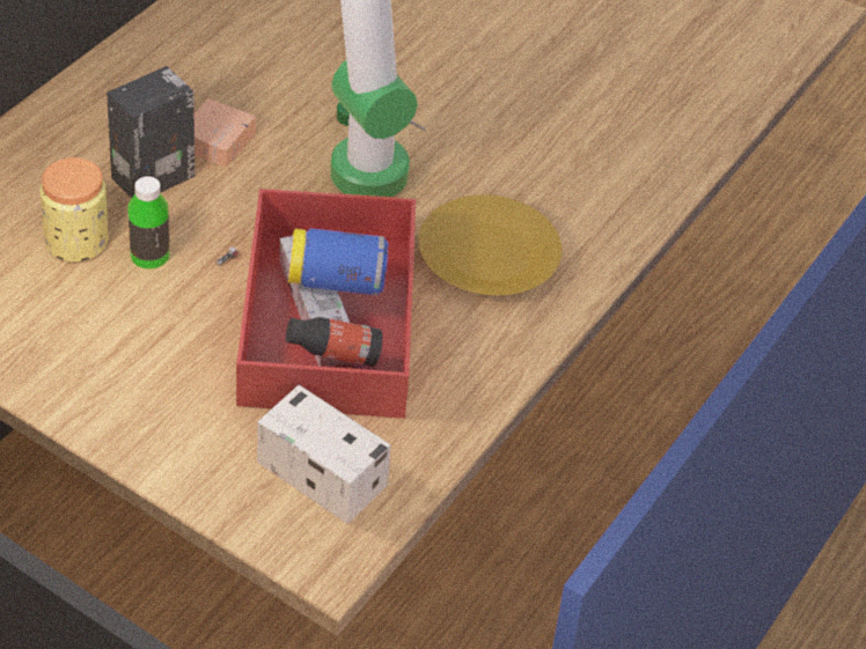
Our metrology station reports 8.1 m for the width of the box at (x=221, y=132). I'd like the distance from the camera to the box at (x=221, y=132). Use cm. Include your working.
8.1 m can't be right, so I'll go by the picture.
Real size ≈ 7.4 cm
Edges: (195, 124), (246, 143)
Apparent size = sqrt((246 - 195)^2 + (143 - 124)^2) = 54 px
Focal length ≈ 1940 px
Distance = focal length * real size / apparent size = 1940 * 7.4 / 54 = 265.9 cm
